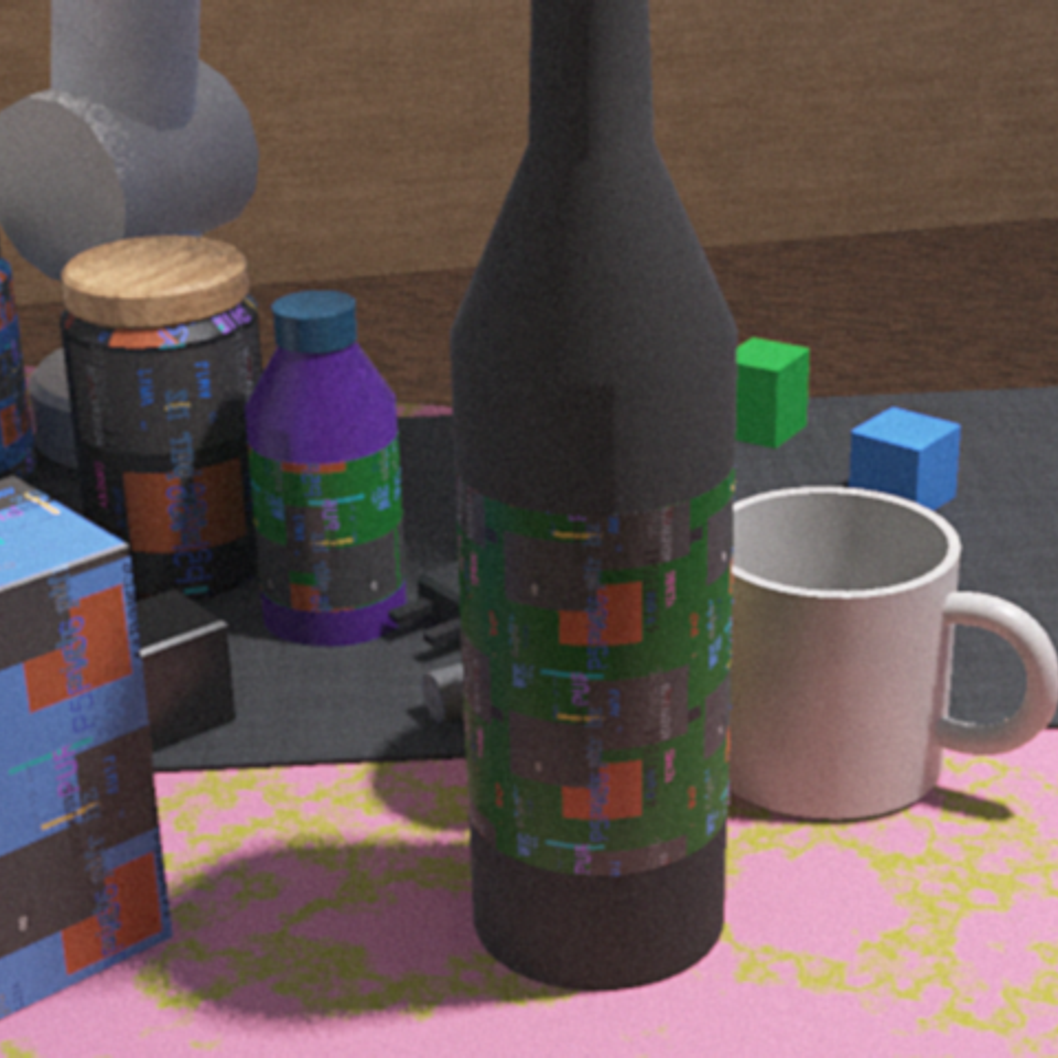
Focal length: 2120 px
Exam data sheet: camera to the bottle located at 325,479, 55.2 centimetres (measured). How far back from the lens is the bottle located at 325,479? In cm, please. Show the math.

Distance from the camera ~ 55.2 cm, as given
So the depth is 55.2 cm.
